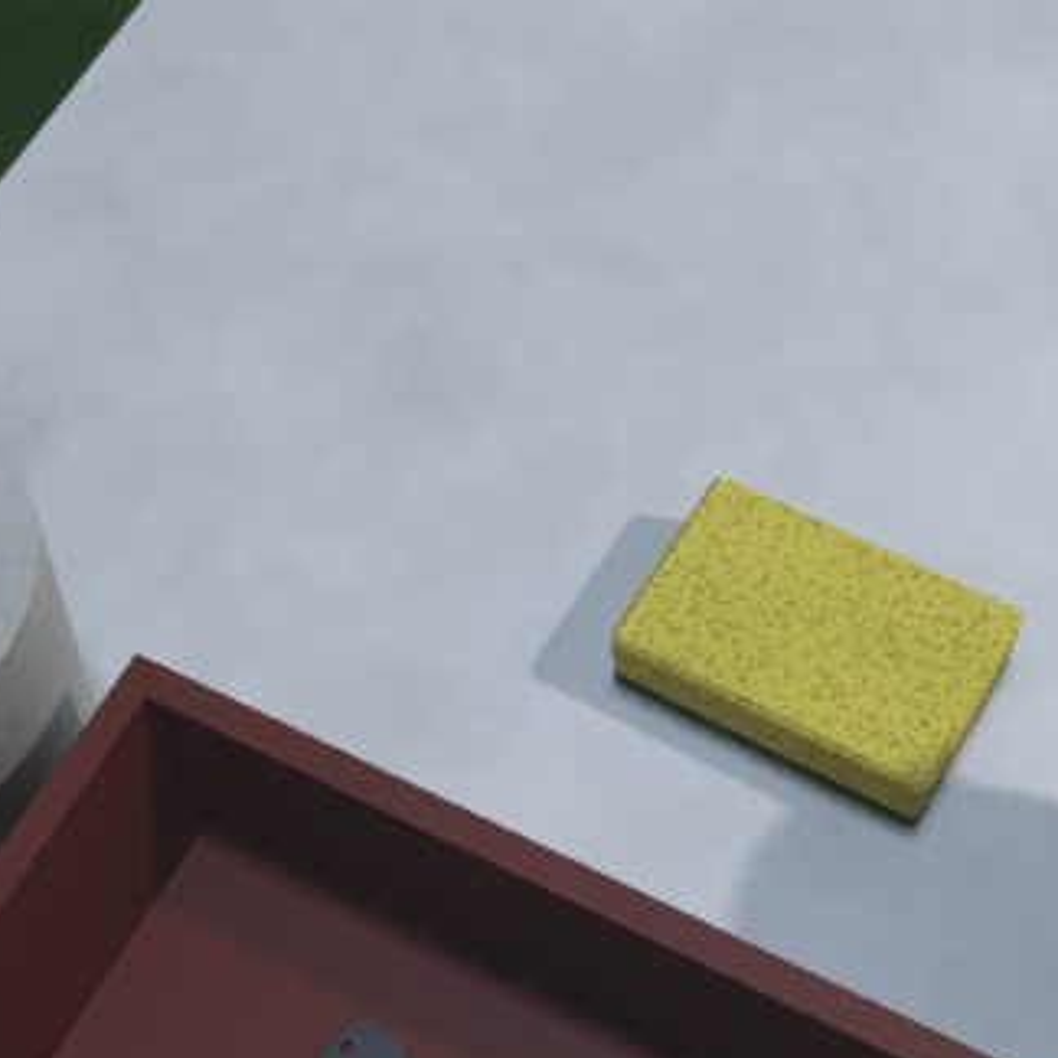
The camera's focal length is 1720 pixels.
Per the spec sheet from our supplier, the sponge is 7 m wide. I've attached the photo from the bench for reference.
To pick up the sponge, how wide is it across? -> Roughly 7 cm. The 7 m figure must have the wrong number or unit.
